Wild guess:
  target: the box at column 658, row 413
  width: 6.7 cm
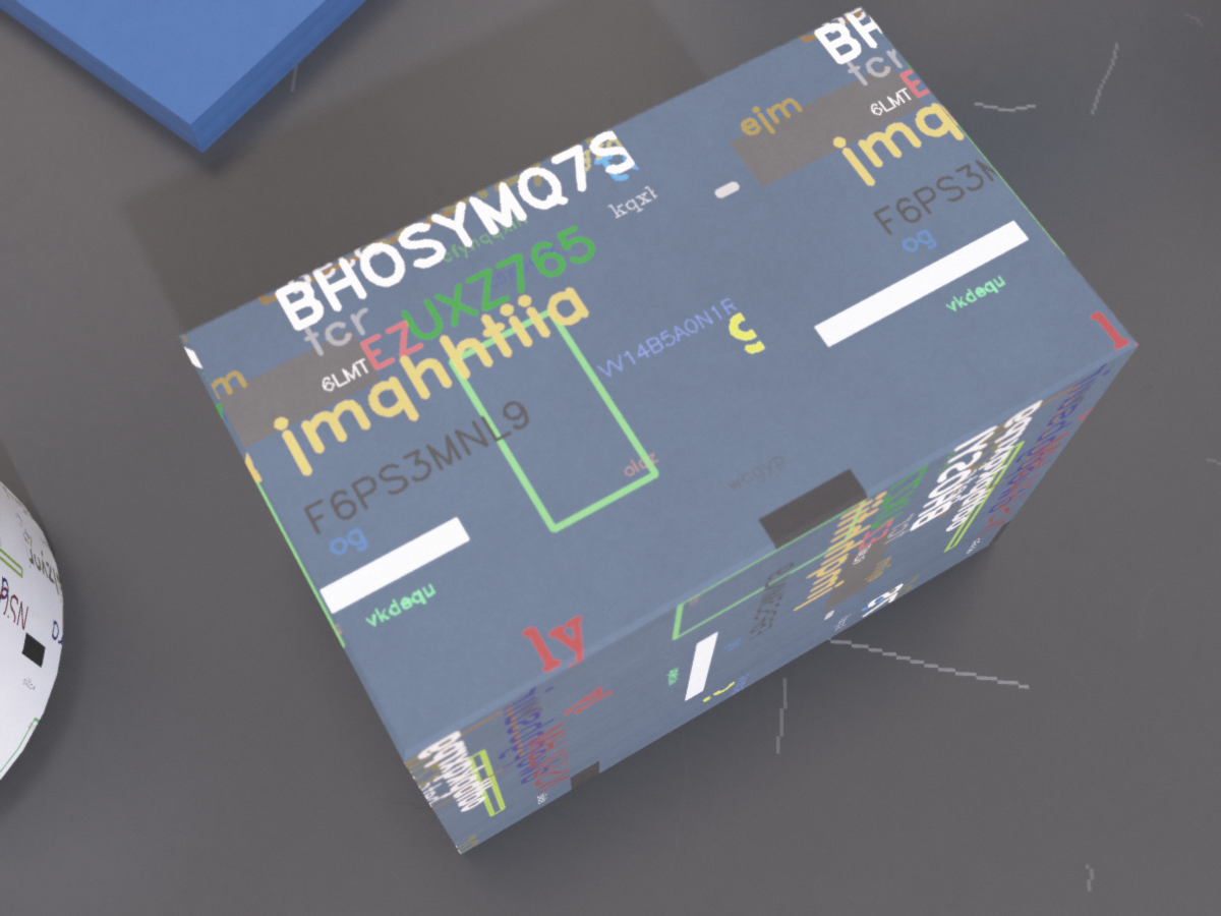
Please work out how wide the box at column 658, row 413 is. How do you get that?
Distance from the camera ≈ 19.3 cm
Edges: (317, 596), (1033, 217)
Size in the image = √((1033 - 317)² + (596 - 217)²) = 810 px
Focal length ≈ 1450 px
Real size = distance from the camera × size in the image / focal length = 19.3 × 810 / 1450 = 10.8 cm
